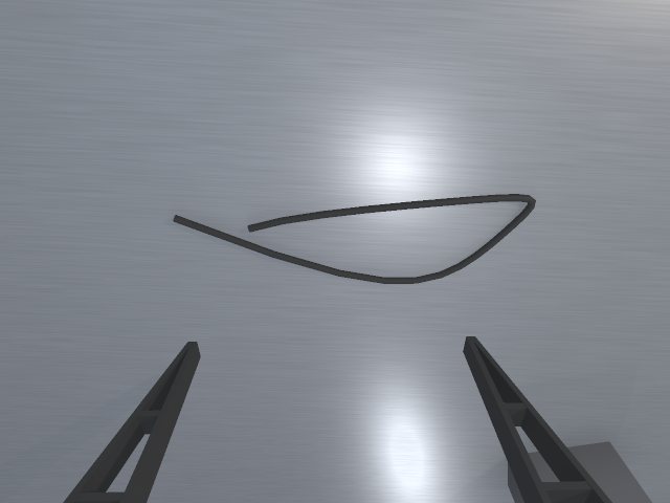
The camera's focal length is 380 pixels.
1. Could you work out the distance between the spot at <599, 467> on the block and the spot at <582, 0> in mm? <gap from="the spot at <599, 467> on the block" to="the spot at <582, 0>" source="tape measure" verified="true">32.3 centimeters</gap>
323 mm
